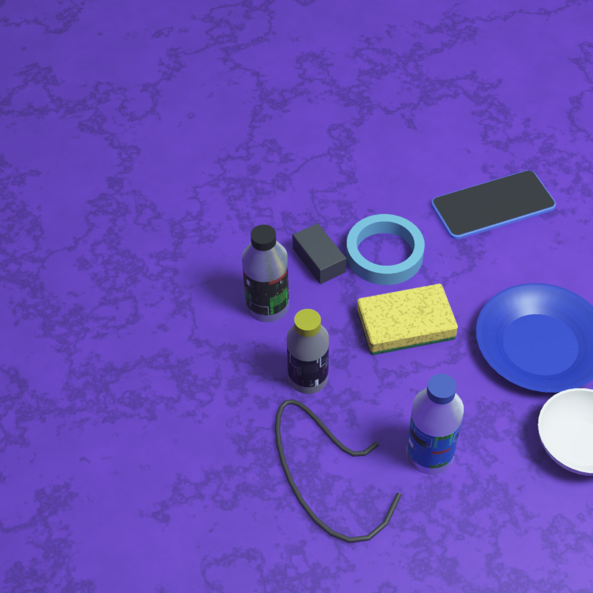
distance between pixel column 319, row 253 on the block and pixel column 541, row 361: 31.1 centimetres
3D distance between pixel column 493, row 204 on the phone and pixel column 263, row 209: 31.4 centimetres
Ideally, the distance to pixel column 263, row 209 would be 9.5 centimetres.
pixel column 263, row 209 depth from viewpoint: 144.2 centimetres
